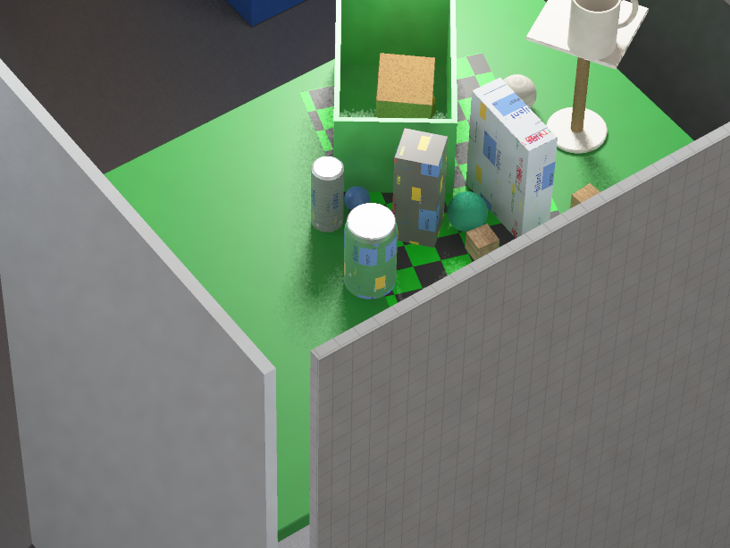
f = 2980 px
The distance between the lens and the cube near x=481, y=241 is 15.8 feet.
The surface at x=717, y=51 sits 16.6 feet from the camera.
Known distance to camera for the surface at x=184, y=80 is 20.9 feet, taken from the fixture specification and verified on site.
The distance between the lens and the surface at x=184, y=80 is 20.9 feet.
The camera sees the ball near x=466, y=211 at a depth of 15.9 feet.
